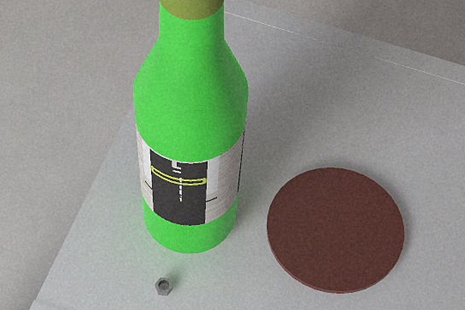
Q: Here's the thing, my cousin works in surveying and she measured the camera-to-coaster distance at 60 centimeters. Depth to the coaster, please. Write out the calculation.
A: Distance ≈ 60.0 cm, as given
There's nothing to calculate: the depth is 60.0 cm.
